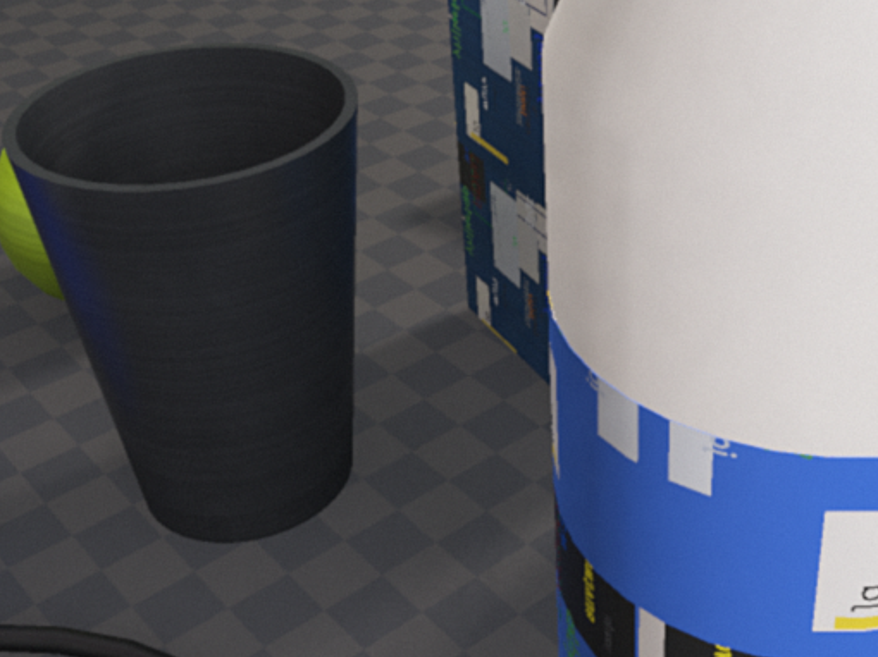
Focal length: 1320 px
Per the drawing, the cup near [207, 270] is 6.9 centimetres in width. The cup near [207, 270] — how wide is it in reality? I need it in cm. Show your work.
Actual span: about 6.9 cm (given)
There's nothing to calculate: the width is 6.9 cm.
